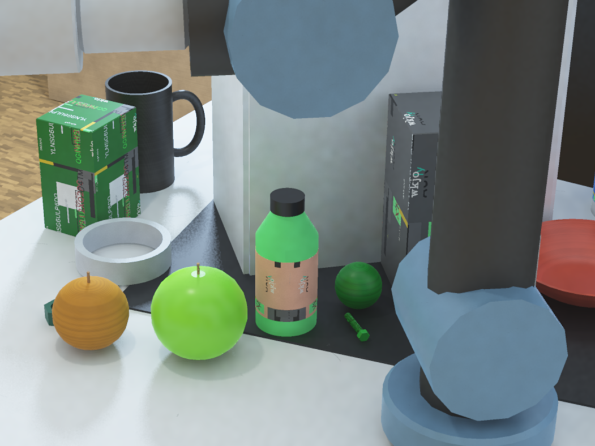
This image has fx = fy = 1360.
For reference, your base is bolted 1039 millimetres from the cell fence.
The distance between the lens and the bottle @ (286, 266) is 1158 millimetres.
